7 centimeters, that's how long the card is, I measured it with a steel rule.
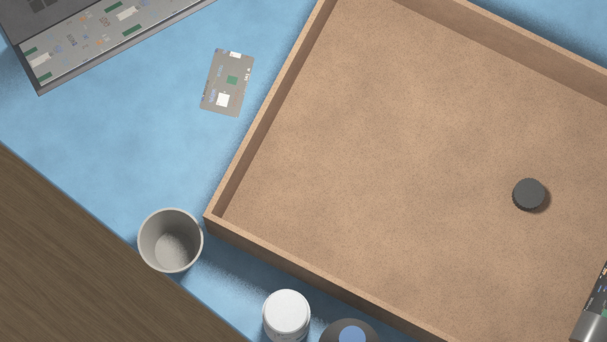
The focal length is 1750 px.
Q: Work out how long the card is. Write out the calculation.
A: Real size ≈ 7.0 cm (as stated)
No estimate is needed, so the answer is 7.0 cm.
